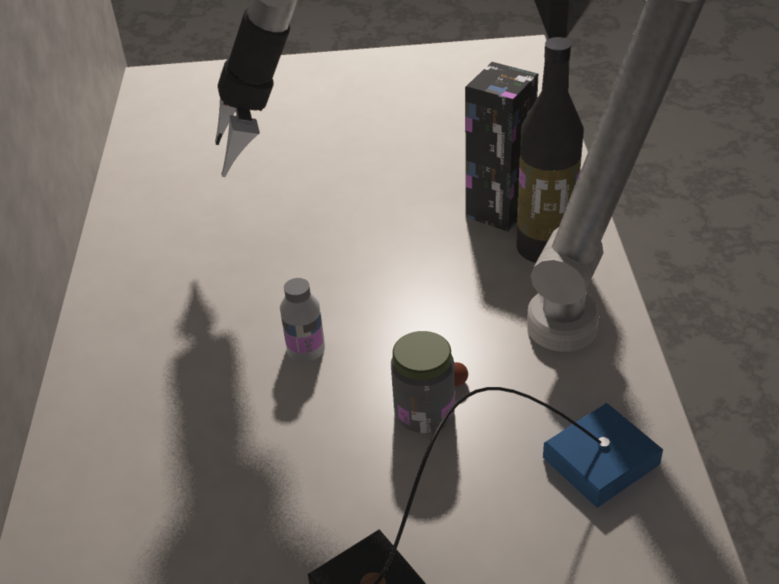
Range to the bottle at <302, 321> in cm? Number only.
117.6
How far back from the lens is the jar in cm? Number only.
107
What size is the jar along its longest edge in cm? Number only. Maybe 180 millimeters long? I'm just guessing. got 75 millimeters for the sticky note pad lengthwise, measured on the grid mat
11.4
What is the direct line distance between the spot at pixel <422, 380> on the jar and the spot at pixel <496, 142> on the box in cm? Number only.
38.3
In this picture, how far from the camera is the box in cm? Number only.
130.1
